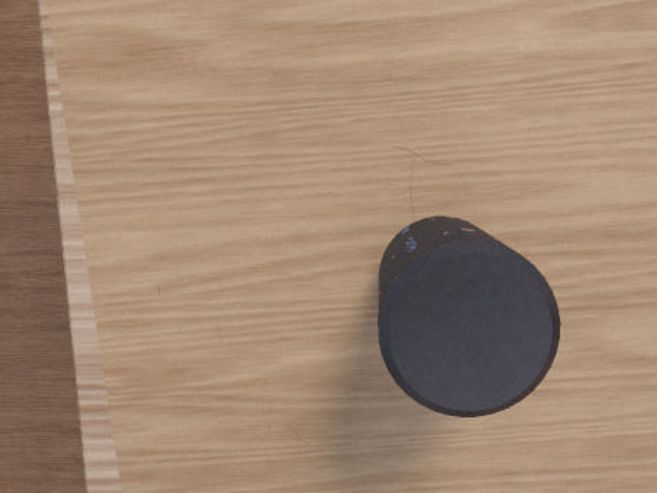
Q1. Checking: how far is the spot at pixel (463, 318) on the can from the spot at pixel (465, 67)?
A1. I'd say 16 centimeters.

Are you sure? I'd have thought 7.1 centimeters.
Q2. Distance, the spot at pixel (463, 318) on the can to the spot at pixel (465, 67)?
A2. Approximately 16 centimeters.

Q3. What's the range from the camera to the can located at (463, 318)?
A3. Close to 23.4 centimeters.

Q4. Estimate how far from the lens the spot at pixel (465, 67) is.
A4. It's roughly 34.1 centimeters from the lens.

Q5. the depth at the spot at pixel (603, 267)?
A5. It's roughly 34.8 centimeters from the lens.

